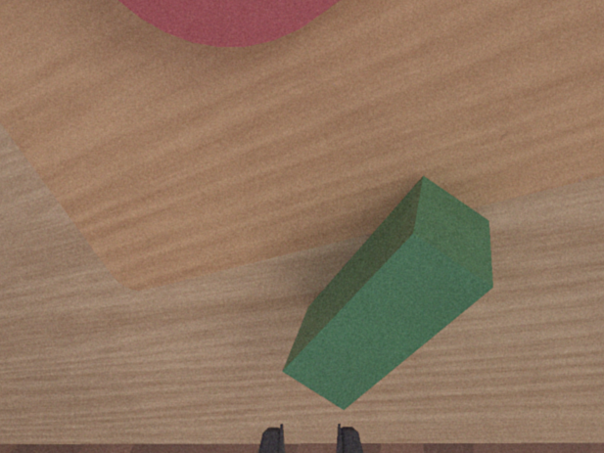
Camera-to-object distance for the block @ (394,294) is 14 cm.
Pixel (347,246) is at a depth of 18 cm.
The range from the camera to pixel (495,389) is 20 cm.
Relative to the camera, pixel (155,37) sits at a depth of 16 cm.
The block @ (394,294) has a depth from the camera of 14 cm.
